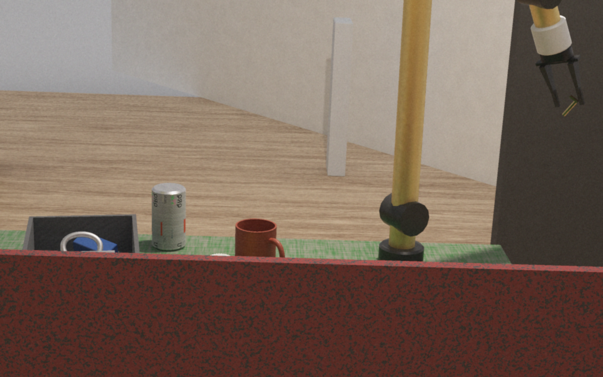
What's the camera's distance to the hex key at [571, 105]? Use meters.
About 2.11 metres.
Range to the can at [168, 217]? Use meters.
About 1.99 metres.
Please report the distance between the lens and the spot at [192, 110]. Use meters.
About 6.09 metres.
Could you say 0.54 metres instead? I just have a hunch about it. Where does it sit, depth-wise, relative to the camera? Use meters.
About 6.09 metres.
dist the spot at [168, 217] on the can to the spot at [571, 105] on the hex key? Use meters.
About 0.85 metres.
